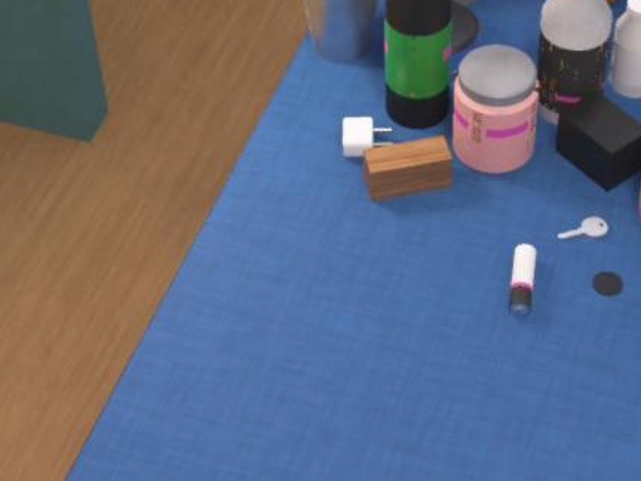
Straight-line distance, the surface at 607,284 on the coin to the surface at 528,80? A straight line from the surface at 607,284 on the coin to the surface at 528,80 would be 19 cm long.
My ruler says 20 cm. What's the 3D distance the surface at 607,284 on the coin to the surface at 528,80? Between the surface at 607,284 on the coin and the surface at 528,80, the distance is 20 cm.
